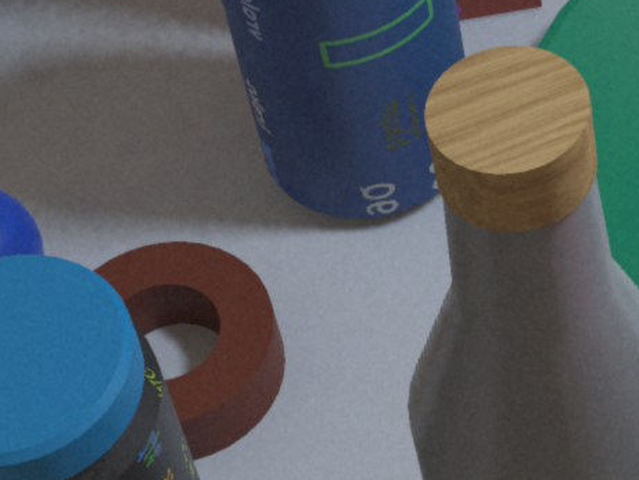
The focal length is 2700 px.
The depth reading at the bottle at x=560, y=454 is 0.533 m.
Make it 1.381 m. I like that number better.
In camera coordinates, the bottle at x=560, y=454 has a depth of 0.533 m.
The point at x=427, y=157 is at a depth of 0.753 m.
